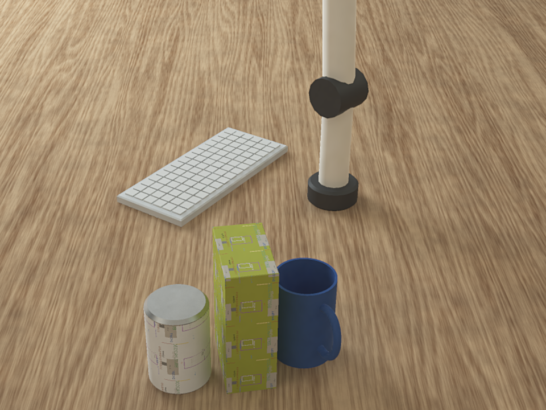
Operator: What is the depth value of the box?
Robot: Close to 93.4 cm.
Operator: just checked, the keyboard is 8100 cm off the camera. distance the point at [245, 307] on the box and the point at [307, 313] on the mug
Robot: 9.1 cm or so.
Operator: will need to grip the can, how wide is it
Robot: My estimate is 7.2 cm.
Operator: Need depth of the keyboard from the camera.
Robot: It looks closer to 140.4 cm, so I'd double-check that 8100 cm.
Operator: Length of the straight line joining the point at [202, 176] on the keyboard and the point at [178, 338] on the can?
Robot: That's roughly 49.9 cm.
